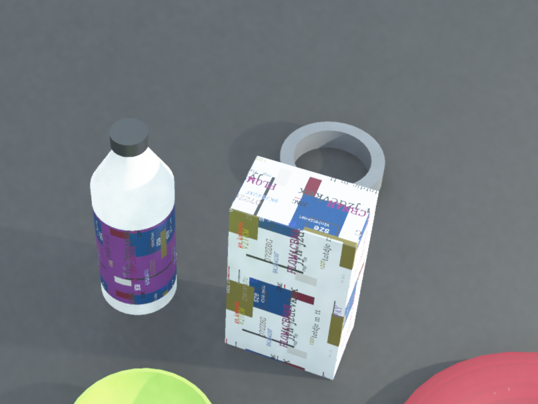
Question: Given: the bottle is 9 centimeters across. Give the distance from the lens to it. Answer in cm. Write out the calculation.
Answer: Real size = 9.0 cm (as stated)
Opposite edges: (94, 219), (174, 213)
Size in the image = sqrt((174 - 94)**2 + (219 - 213)**2) = 80 px
Focal length ~ 1040 px
Distance = focal length * real size / size in the image = 1040 * 9.0 / 80 = 117.0 cm
